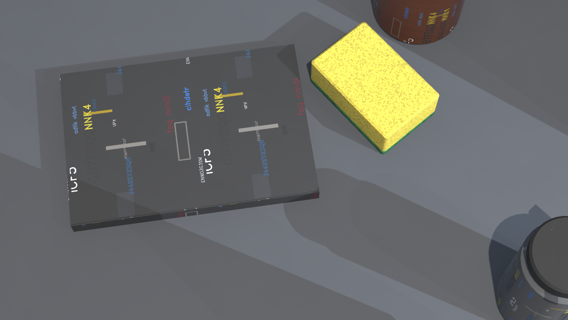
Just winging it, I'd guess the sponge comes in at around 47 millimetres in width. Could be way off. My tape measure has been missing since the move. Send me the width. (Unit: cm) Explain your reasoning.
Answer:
Distance ≈ 98.5 cm
Edge pixels: (344, 115), (402, 58)
Span in the image = √((402 - 344)² + (115 - 58)²) = 81 px
Focal length ≈ 1070 px
True span = distance · span in the image / focal length = 98.5 · 81 / 1070 = 7.5 cm
